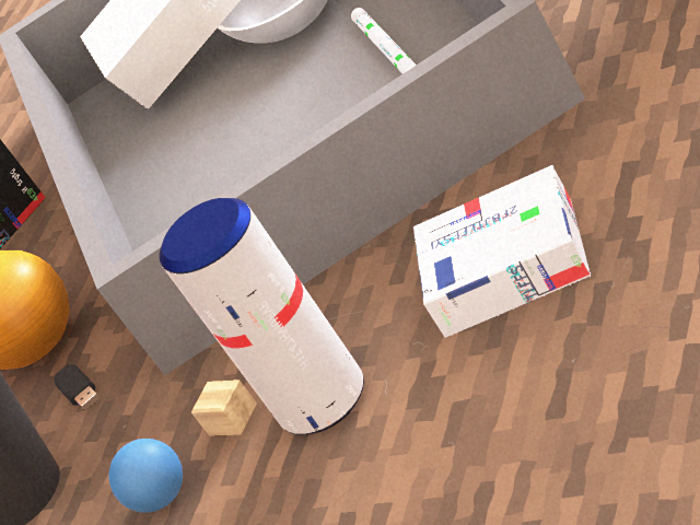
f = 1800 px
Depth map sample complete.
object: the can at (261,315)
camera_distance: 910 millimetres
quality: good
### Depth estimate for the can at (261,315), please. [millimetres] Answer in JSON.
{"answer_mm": 910}

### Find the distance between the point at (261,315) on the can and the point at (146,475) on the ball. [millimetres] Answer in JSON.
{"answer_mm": 116}

